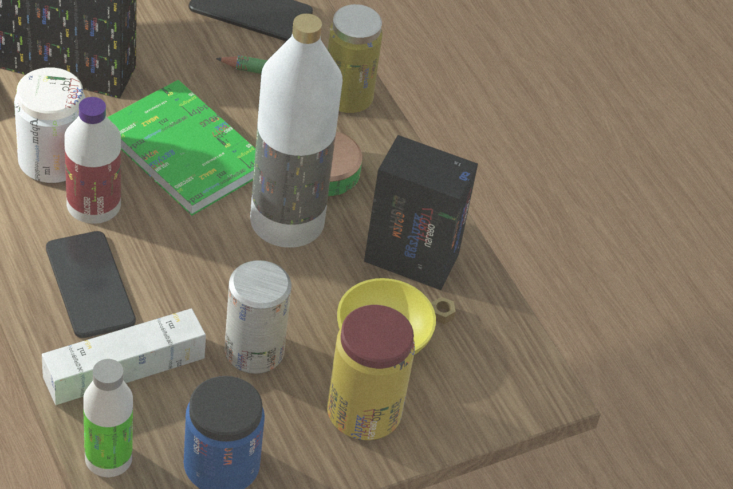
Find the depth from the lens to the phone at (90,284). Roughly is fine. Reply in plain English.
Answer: Depth: 2.1 meters.
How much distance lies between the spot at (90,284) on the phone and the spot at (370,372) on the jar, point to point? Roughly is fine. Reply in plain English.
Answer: I'd say 0.4 meters.
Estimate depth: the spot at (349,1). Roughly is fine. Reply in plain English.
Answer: 3.8 meters from the camera.
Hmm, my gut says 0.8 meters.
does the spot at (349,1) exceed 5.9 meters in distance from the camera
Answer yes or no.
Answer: no
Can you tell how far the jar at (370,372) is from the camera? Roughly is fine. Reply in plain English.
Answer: About 1.9 meters from the camera.
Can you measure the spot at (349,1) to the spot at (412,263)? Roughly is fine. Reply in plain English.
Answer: 1.7 meters
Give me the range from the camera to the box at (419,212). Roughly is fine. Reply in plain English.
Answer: Its depth is about 2 meters.
